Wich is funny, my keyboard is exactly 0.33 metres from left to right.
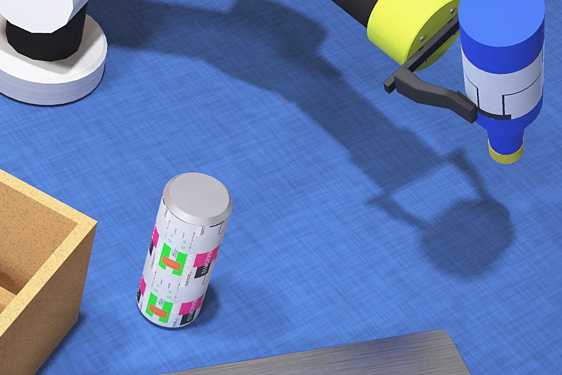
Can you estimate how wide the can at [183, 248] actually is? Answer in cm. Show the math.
Depth ≈ 92.4 cm
Endpoints: (151, 240), (215, 260)
Size in the image = √((215 − 151)² + (260 − 240)²) = 67 px
Focal length ≈ 1220 px
Real size = depth × size in the image ÷ focal length = 92.4 × 67 ÷ 1220 = 5.1 cm
